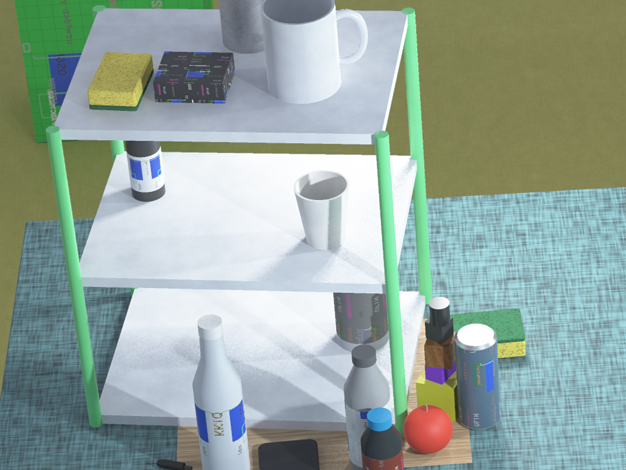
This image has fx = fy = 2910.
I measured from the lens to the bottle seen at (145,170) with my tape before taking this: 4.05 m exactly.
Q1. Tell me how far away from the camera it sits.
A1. 4.05 m

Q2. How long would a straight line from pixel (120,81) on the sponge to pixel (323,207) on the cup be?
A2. 0.32 m

